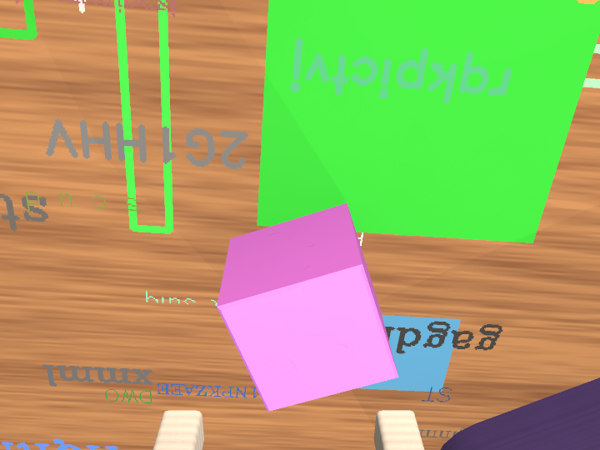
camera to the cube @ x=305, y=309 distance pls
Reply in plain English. Seen from the camera, the cube @ x=305, y=309 lies at a depth of 14.4 centimeters.
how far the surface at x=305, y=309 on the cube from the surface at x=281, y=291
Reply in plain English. A string stretched from the surface at x=305, y=309 on the cube to the surface at x=281, y=291 would measure 0.9 centimeters.
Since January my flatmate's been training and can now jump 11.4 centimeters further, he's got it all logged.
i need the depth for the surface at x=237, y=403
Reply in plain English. The surface at x=237, y=403 is at a depth of 21.3 centimeters.
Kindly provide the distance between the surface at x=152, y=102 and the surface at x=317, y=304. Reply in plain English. A straight line from the surface at x=152, y=102 to the surface at x=317, y=304 would be 7.7 centimeters long.
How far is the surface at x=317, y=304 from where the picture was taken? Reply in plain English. The camera is separated from the surface at x=317, y=304 by 14.3 centimeters.
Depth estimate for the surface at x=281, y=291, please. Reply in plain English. The camera sees the surface at x=281, y=291 at a depth of 14.1 centimeters.
